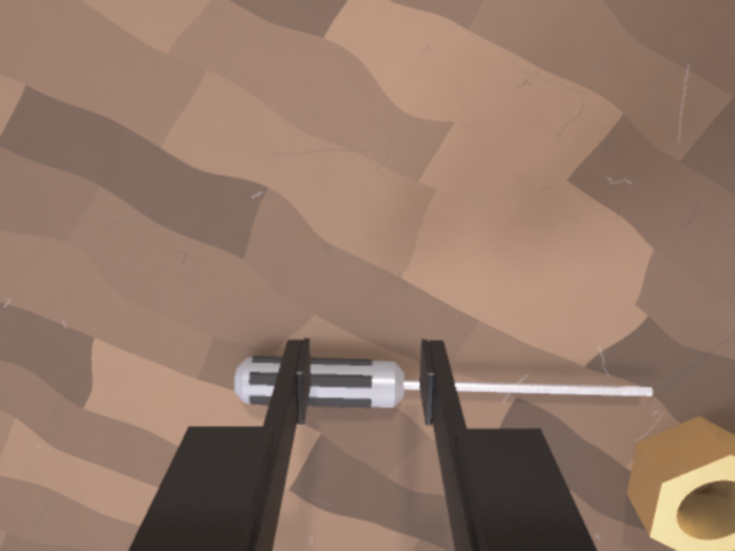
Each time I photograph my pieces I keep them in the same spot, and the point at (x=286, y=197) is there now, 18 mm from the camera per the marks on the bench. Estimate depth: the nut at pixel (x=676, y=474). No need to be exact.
~19 centimetres

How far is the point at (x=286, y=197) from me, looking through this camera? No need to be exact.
18 mm can't be right. It looks like about 18 centimetres.

